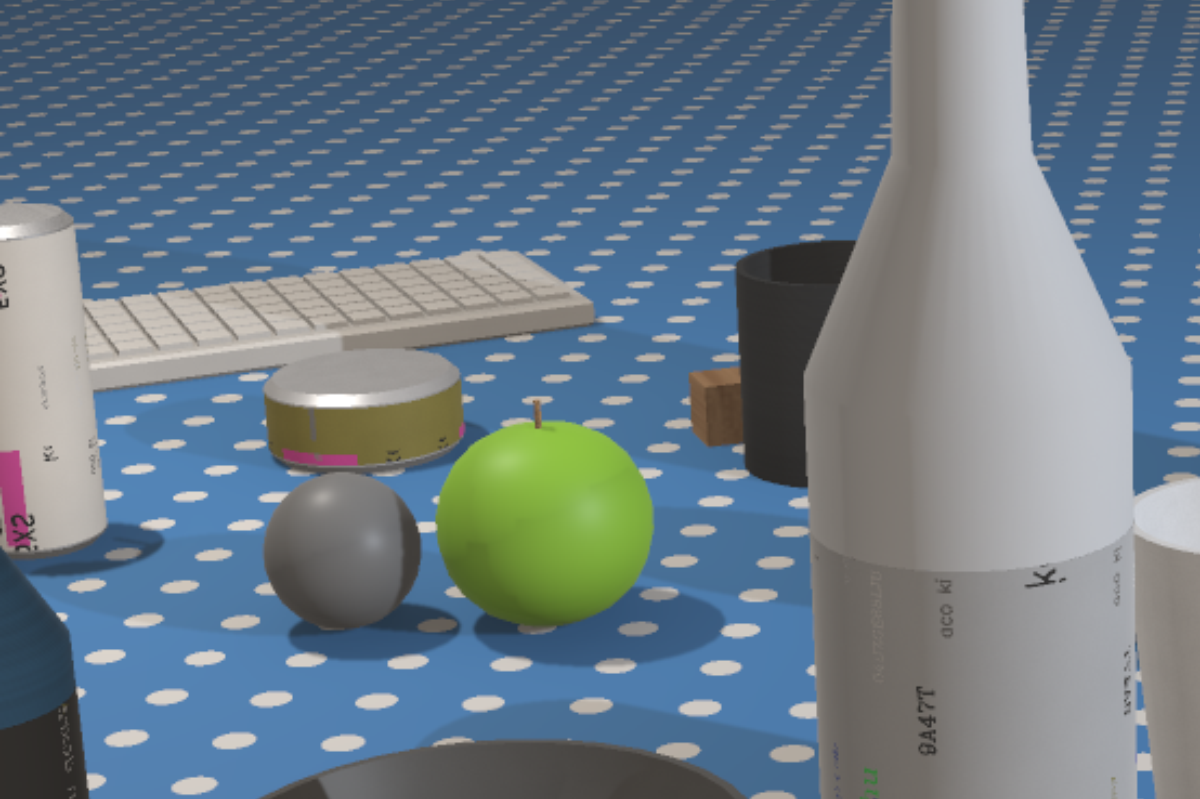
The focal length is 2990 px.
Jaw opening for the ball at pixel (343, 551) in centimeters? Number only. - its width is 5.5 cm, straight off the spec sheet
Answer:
5.5
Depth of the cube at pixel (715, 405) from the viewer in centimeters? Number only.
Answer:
128.6
